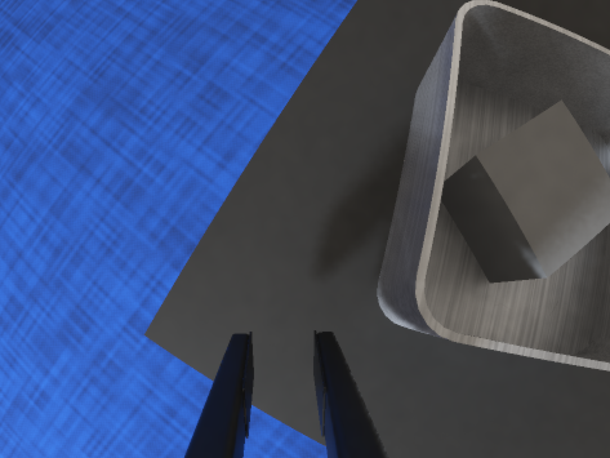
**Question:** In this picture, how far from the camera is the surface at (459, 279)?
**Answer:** 17.2 cm

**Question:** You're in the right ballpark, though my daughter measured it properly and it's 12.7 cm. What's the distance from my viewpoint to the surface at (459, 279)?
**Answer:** 12.7 cm

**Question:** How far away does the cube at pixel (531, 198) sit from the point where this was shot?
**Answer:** 9.5 cm

